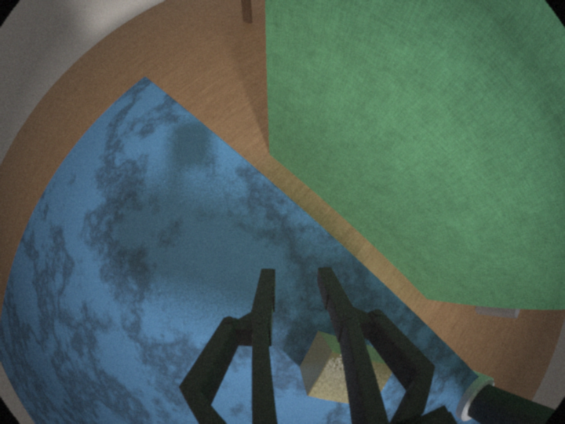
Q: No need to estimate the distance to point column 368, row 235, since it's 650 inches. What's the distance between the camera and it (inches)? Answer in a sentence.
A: 650 inches can't be right. It looks like about 36.8 inches.
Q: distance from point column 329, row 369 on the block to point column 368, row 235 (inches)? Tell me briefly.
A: About 34.9 inches, straight-line.
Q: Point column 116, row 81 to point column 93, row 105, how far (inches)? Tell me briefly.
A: Estimated: 12.5 inches.
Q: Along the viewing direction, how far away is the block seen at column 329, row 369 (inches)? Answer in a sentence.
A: Its depth is about 5.1 inches.
